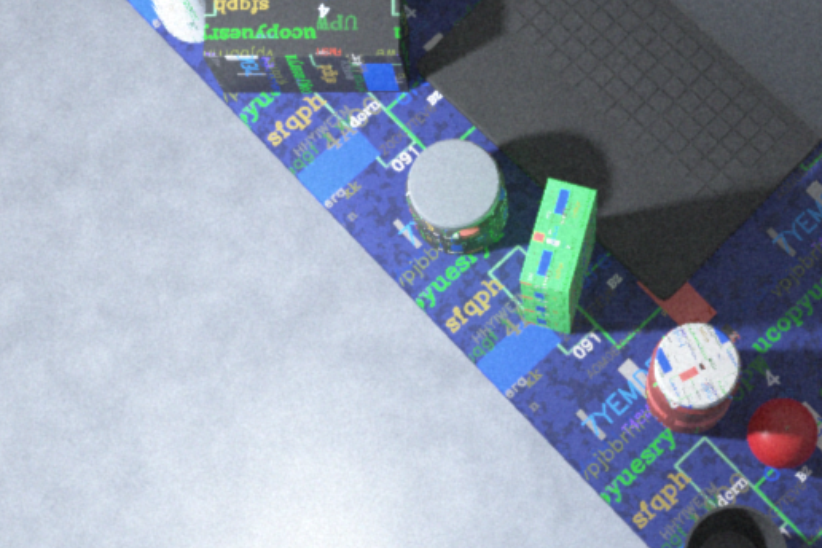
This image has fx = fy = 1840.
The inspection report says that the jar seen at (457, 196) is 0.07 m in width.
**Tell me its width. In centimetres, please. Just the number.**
7

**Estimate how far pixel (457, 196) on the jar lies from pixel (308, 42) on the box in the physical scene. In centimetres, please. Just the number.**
16

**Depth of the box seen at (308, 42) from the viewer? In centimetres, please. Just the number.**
133

